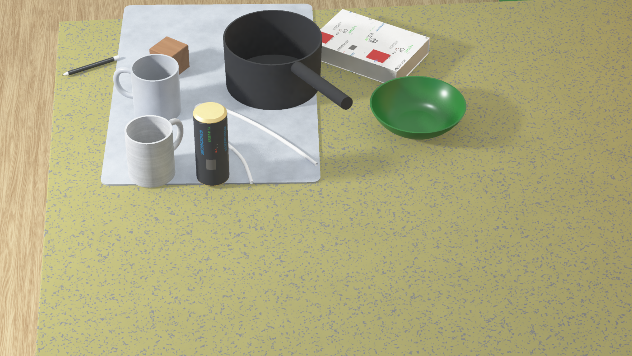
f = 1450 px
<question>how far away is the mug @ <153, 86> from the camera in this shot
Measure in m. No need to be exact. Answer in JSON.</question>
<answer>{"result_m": 2.4}</answer>
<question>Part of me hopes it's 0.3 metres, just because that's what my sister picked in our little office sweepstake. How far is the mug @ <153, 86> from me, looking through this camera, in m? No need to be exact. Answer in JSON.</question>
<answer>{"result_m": 2.4}</answer>
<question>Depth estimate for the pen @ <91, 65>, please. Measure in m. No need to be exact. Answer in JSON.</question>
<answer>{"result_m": 2.6}</answer>
